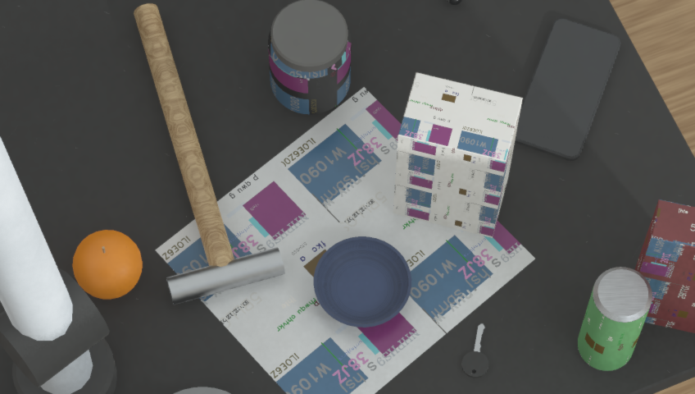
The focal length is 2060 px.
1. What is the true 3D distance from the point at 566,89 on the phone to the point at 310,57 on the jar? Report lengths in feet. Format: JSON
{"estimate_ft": 0.9}
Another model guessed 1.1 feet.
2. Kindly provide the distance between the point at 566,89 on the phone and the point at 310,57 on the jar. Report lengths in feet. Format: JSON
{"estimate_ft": 0.9}
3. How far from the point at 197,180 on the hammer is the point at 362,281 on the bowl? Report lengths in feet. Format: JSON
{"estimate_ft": 0.6}
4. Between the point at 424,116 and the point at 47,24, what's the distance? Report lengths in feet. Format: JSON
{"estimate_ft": 1.5}
